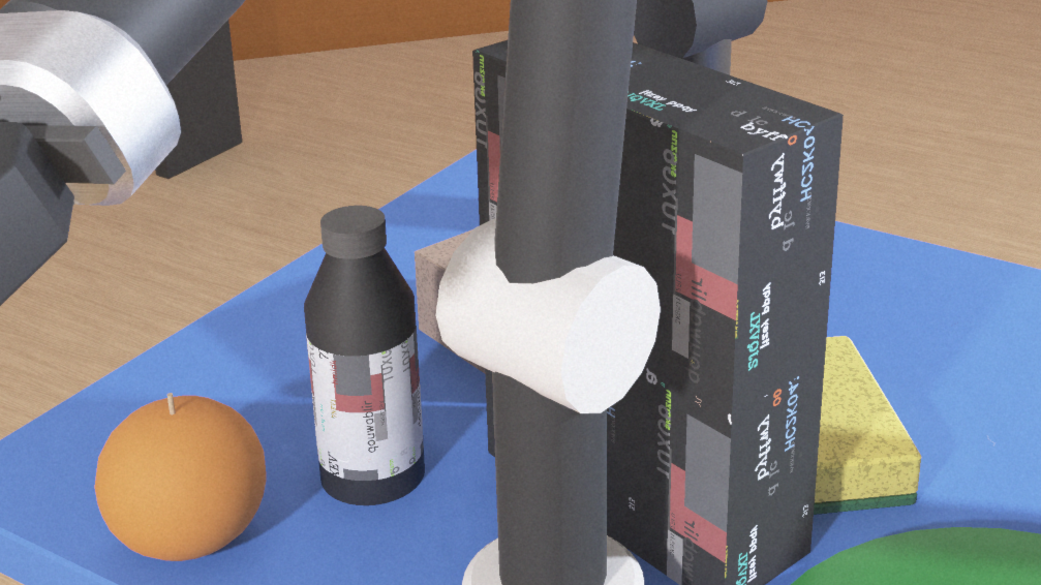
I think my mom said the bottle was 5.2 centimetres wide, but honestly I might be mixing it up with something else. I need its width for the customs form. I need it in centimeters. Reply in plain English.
5.1 centimetres, roughly.
